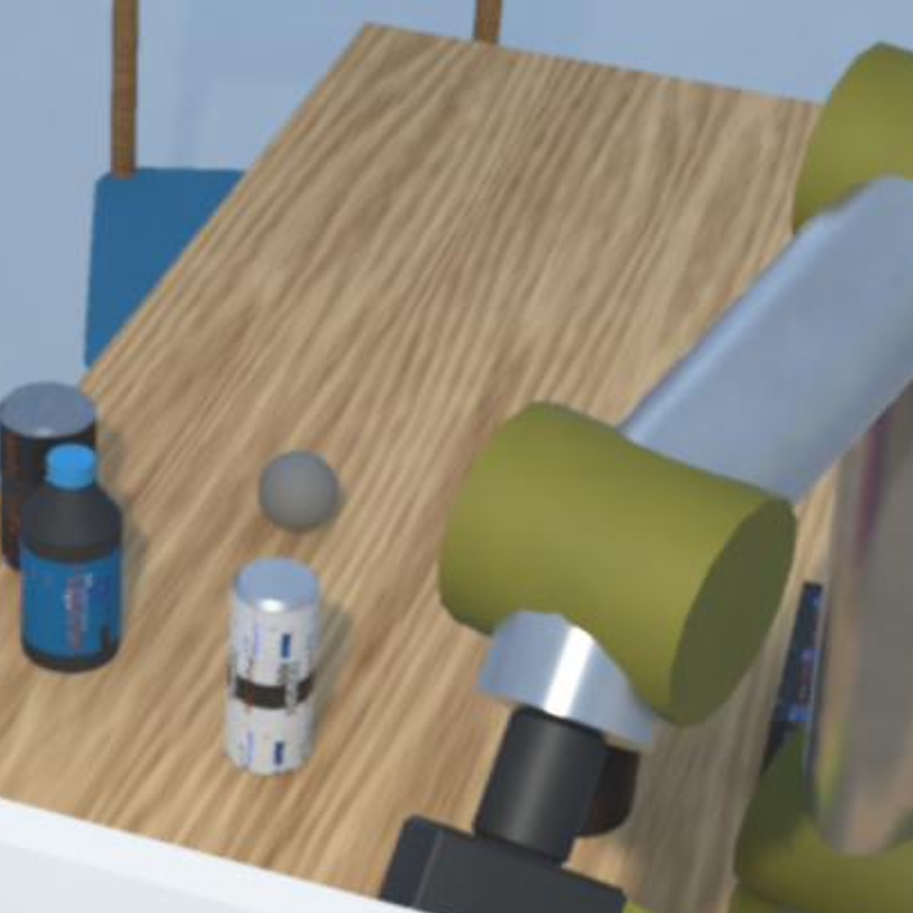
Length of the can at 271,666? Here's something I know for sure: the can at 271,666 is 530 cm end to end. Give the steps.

530 cm can't be right, so I'll go by the picture.
Distance from the camera ≈ 158.0 cm
Edges: (267, 774), (277, 558)
Span in the image = √((277 - 267)² + (774 - 558)²) = 216 px
Focal length ≈ 2600 px
Physical span = distance from the camera · span in the image / focal length = 158.0 · 216 / 2600 = 13.1 cm
